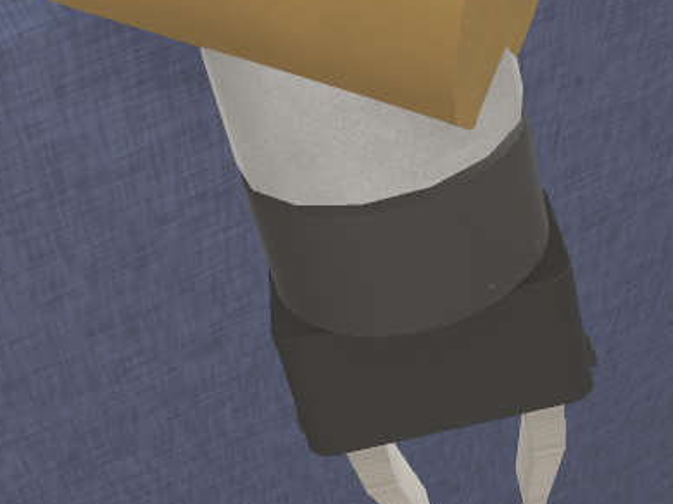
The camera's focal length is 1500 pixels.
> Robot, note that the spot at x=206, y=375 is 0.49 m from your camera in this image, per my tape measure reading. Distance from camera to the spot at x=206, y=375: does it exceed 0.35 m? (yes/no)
yes
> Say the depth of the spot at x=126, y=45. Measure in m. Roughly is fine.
0.36 m
